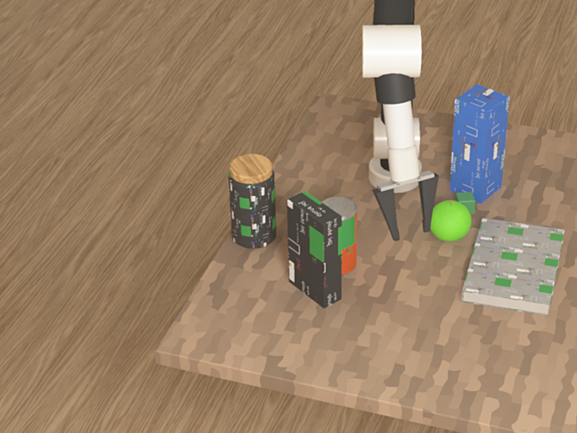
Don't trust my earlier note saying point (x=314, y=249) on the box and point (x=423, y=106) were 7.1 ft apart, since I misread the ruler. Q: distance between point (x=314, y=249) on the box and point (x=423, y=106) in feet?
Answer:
7
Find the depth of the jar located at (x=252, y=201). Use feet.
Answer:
7.5
